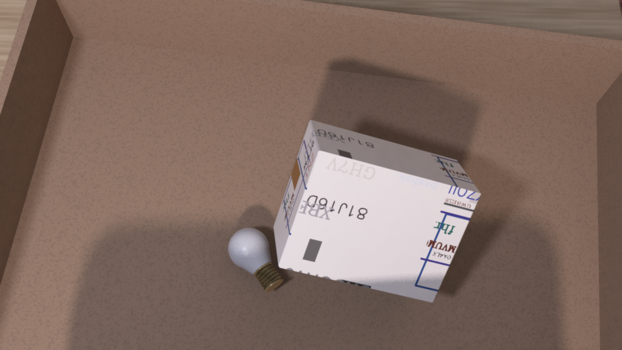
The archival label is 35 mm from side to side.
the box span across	108 mm.
